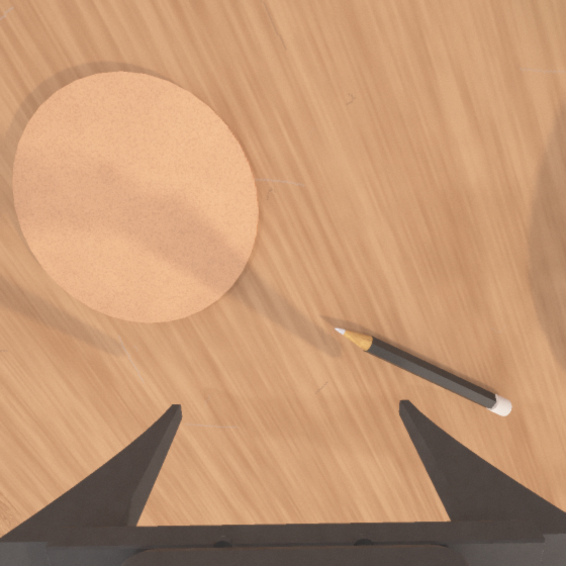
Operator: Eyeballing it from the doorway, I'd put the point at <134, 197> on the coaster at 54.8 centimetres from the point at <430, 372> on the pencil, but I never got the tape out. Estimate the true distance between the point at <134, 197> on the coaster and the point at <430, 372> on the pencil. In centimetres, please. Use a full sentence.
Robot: The segment joining the point at <134, 197> on the coaster and the point at <430, 372> on the pencil has a length of 14.9 centimetres.
